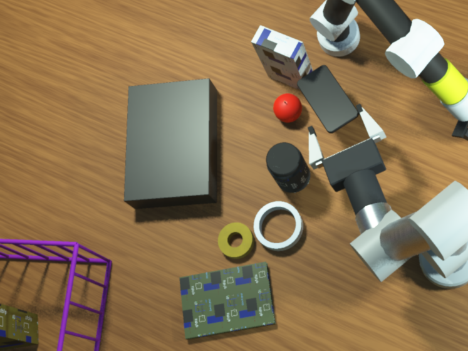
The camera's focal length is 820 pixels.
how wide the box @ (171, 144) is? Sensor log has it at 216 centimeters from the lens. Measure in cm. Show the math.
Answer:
Depth = 216.0 cm (from the question)
Edge pixels: (126, 143), (217, 143)
Size in the image = 217 - 126 = 91 px
Real size = depth * size in the image / focal length = 216.0 * 91 / 820 = 24.0 cm
